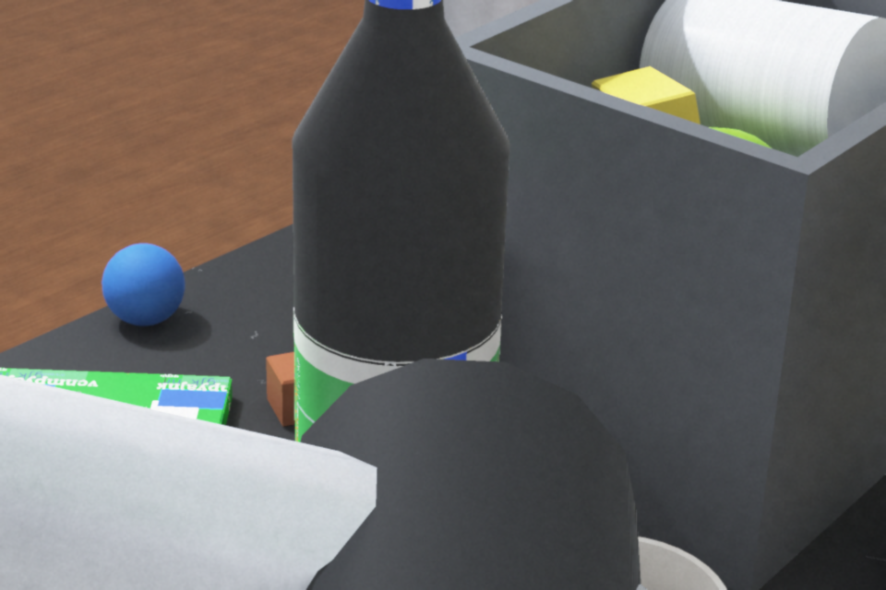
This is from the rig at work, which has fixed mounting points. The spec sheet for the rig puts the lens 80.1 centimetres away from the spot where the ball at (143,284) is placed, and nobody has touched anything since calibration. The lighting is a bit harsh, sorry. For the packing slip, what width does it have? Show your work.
Distance = 80.1 cm (given)
Opposite edges: (114, 256), (172, 313)
Apparent size = sqrt((172 - 114)^2 + (313 - 256)^2) = 81 px
Focal length: about 1910 px
Real size = distance * apparent size / focal length = 80.1 * 81 / 1910 = 3.4 cm
